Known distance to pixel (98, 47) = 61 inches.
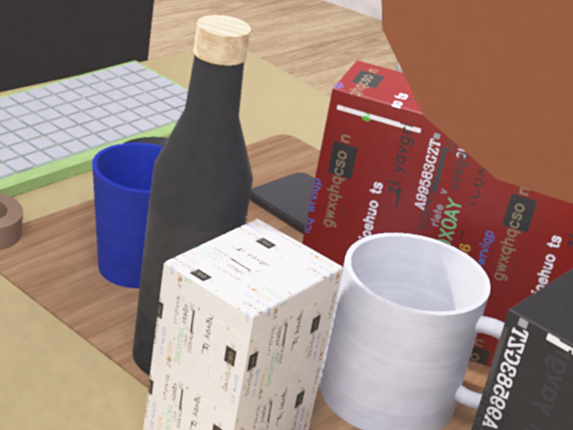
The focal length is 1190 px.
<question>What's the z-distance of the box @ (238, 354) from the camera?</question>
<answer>The camera is 28.4 inches from the box @ (238, 354).</answer>
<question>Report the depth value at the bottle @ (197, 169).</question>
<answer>It's 31.2 inches away.</answer>
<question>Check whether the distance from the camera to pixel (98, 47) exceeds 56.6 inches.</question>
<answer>Yes.</answer>
